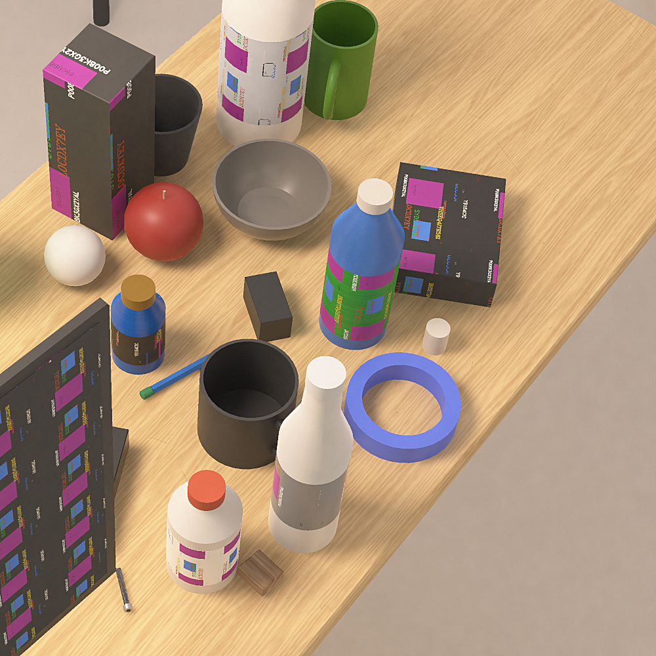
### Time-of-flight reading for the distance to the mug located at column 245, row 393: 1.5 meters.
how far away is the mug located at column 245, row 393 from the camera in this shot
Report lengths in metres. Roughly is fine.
1.5 meters.

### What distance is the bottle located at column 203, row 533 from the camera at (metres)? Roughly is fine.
1.3 meters.

